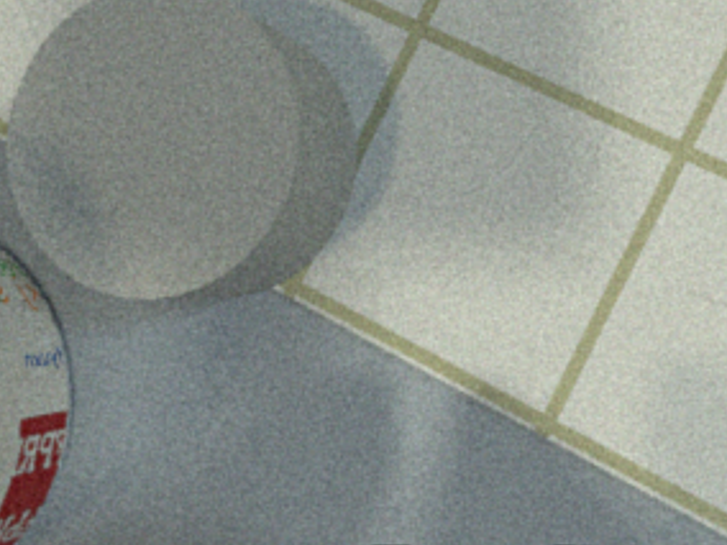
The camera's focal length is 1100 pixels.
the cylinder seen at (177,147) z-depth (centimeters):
16
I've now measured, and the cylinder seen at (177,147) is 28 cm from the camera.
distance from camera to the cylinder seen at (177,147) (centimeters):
28
